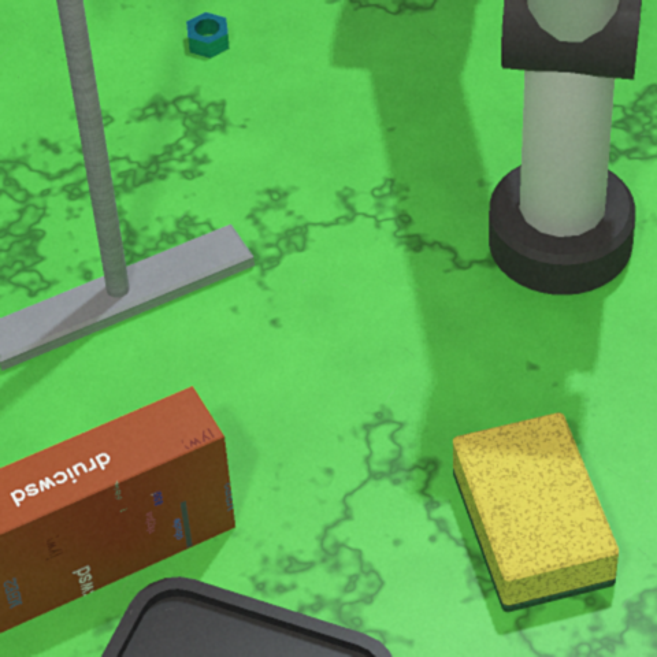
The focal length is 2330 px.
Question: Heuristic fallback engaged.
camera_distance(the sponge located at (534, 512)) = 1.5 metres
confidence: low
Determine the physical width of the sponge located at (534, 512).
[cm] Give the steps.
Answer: Depth ≈ 122.9 cm
Edge pixels: (475, 532), (592, 490)
Apparent span = √((592 − 475)² + (532 − 490)²) = 124 px
Actual span = depth × apparent span / focal length = 122.9 × 124 / 2330 = 6.5 cm
